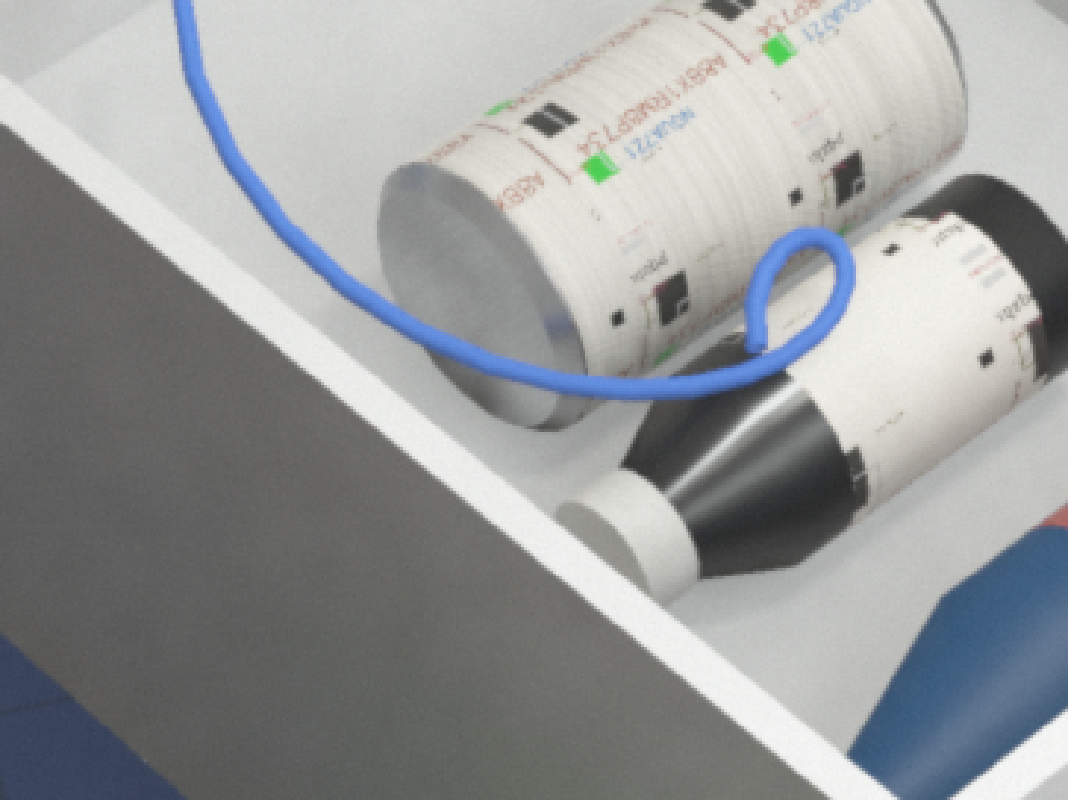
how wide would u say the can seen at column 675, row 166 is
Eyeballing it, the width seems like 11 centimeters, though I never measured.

Close to 6.2 centimeters.

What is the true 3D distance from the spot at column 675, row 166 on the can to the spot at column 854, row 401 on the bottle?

I'd say 6.6 centimeters.

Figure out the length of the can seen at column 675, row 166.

I'd say 13 centimeters.

